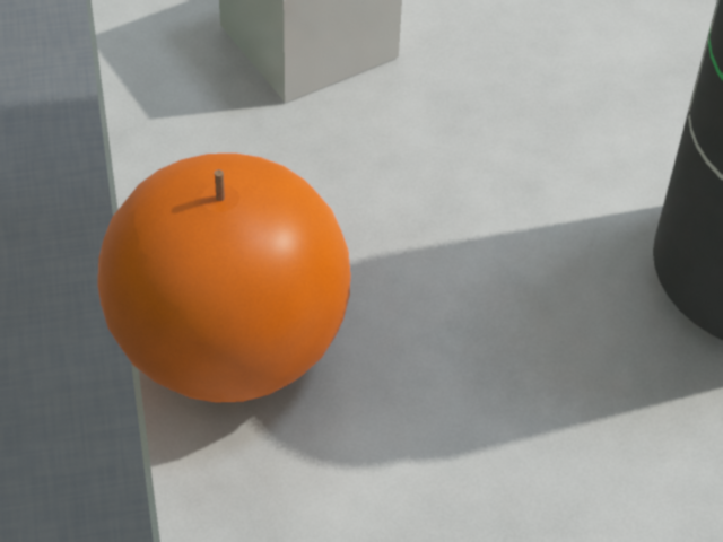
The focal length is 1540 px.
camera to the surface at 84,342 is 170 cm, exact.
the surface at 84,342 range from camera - 170 cm
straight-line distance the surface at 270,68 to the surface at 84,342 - 99.6 cm
